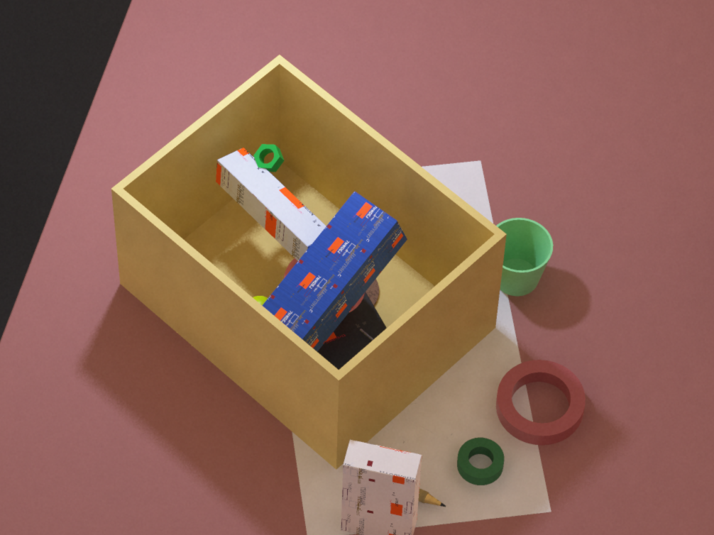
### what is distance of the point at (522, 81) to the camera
389 cm

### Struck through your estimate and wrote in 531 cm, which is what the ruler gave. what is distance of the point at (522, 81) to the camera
531 cm

